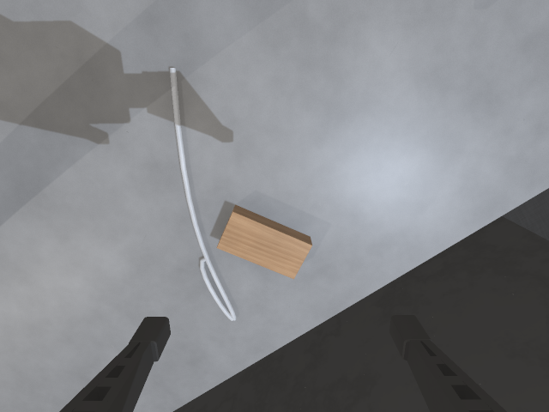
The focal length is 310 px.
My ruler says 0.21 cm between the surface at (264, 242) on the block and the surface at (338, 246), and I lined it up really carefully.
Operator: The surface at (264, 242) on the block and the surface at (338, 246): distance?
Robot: That 0.21 cm doesn't fit this picture. I'd estimate 8 cm.
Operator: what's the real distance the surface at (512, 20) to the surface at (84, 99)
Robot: 39 cm.
